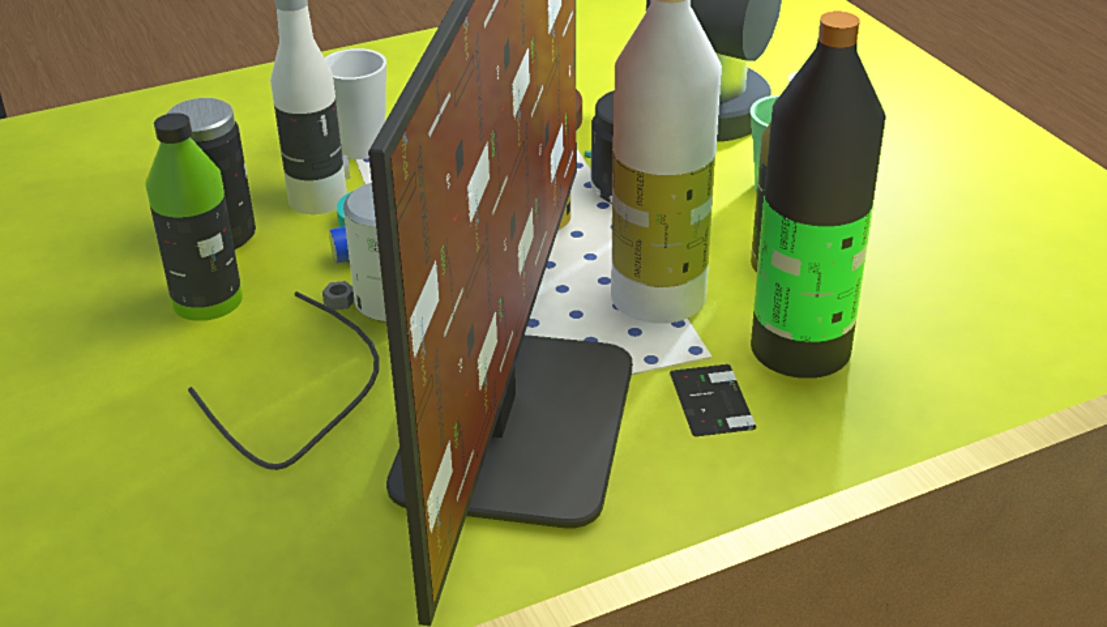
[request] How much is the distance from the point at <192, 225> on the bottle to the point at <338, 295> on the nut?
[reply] about 0.15 m
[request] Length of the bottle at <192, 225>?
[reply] about 0.19 m
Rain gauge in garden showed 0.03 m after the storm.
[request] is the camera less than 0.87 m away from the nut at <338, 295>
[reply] nope
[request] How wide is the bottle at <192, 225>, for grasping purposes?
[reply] about 0.06 m
